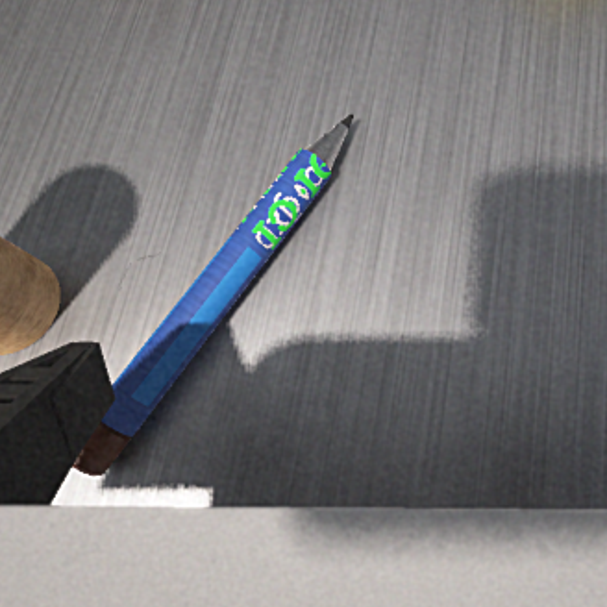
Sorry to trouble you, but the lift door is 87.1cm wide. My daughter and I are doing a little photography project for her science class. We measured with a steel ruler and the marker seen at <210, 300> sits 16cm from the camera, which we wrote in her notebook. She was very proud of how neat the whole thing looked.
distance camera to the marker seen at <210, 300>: 16cm
